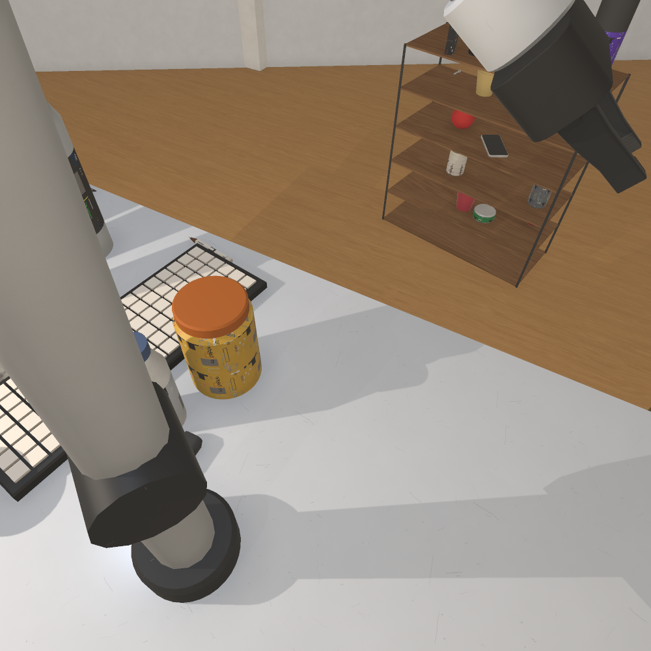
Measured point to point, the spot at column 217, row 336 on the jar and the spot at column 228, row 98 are 2.81m apart.
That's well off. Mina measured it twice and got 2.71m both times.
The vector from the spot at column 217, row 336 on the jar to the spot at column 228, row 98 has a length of 2.71m.
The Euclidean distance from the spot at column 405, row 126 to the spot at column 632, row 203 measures 1.17m.
